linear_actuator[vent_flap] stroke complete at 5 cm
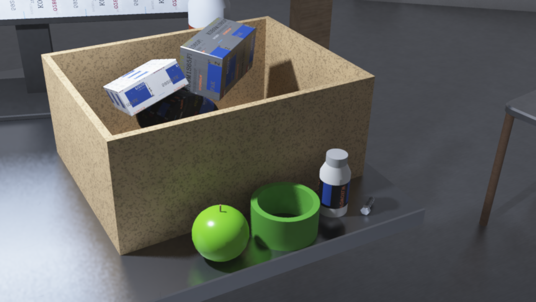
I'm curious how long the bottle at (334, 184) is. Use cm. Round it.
10
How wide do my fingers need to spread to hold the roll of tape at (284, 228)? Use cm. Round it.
9
